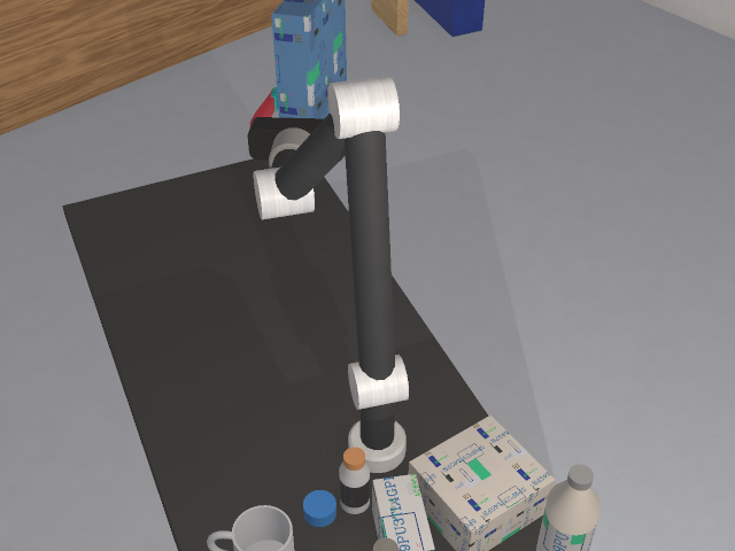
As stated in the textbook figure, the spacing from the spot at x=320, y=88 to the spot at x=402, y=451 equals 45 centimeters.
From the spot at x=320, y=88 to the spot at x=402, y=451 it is 45 centimeters.
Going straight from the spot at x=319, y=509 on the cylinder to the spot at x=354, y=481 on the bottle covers 6 centimeters.
